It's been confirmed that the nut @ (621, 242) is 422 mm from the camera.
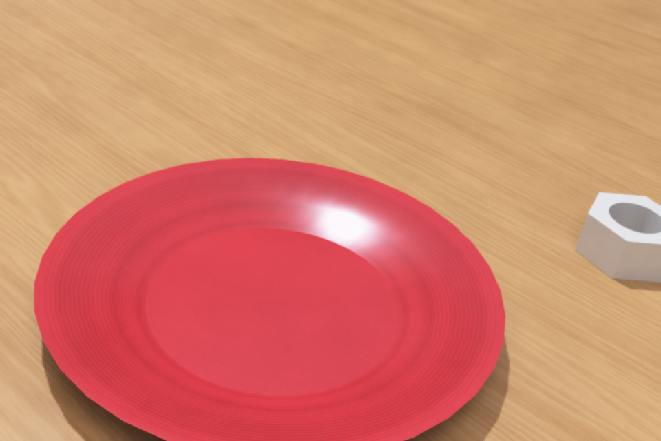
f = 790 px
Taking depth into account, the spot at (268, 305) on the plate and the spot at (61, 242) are 101 mm apart.
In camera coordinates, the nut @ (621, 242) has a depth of 422 mm.
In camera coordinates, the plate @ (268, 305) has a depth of 374 mm.
